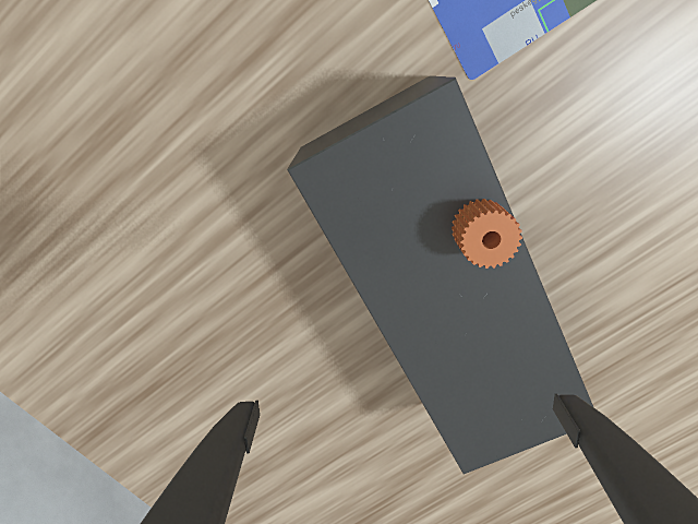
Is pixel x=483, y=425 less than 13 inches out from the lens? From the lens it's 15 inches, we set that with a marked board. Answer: no
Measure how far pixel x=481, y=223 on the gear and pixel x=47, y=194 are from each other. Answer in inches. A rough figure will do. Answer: 14
